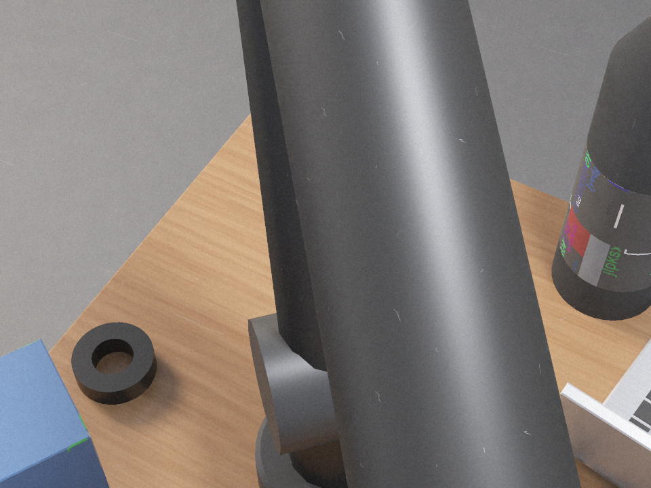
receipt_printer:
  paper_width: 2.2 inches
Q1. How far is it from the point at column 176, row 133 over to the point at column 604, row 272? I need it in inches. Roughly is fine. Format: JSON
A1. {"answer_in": 53}

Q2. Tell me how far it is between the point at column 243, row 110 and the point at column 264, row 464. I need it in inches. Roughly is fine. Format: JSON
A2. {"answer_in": 55}

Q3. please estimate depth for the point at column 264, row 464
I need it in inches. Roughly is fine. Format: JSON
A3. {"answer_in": 30}

